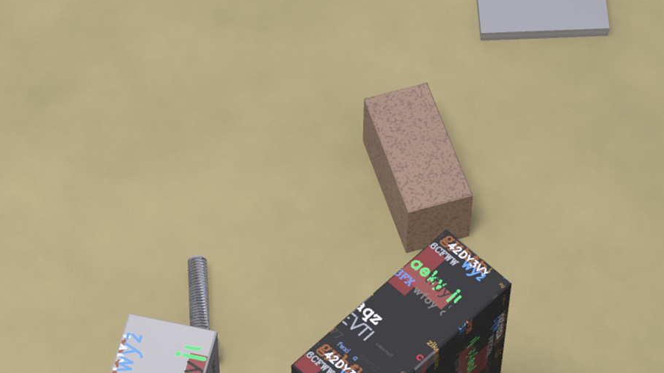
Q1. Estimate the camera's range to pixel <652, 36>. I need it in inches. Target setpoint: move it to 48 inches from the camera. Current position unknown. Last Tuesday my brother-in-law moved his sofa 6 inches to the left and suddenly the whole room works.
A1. 56 inches

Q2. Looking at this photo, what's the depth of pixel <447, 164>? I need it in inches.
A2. 53 inches

